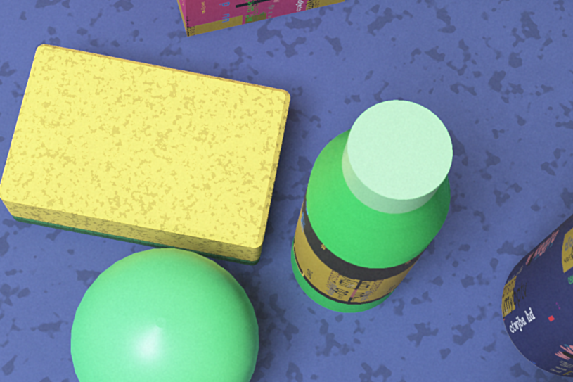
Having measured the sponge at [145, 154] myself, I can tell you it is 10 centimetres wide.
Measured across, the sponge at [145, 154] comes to 10 centimetres.
